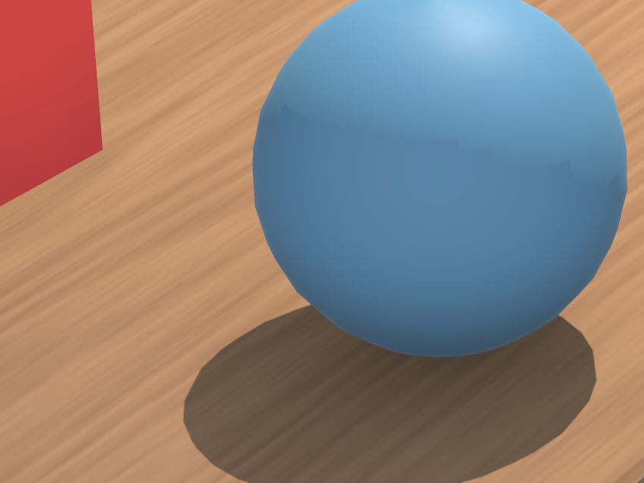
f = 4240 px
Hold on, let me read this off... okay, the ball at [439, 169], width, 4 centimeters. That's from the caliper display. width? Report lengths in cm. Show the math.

Real span: about 4.0 cm (your figure)
No estimate is needed, so the answer is 4.0 cm.
